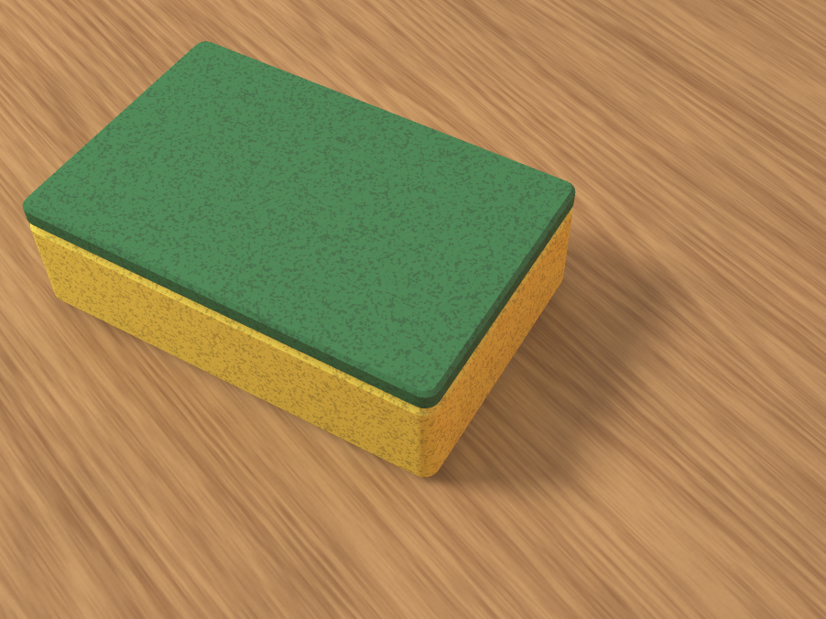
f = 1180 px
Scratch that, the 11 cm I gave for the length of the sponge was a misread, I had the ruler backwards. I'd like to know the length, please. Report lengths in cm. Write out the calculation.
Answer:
Depth ≈ 29.4 cm
Edges: (97, 133), (521, 343)
Apparent span = sqrt((521 - 97)^2 + (343 - 133)^2) = 473 px
Actual span = depth * apparent span / focal length = 29.4 * 473 / 1180 = 11.8 cm
